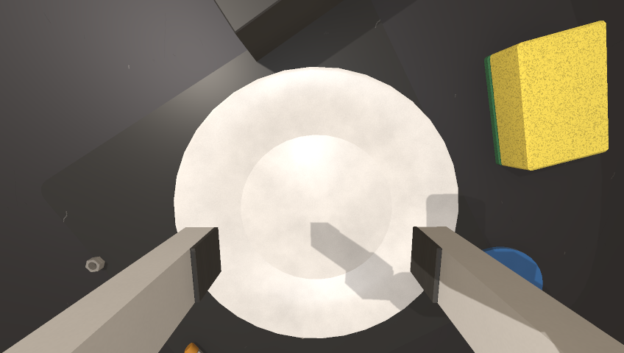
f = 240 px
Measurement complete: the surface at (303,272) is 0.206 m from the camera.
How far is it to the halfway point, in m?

0.103 m

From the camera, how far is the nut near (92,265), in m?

about 0.203 m

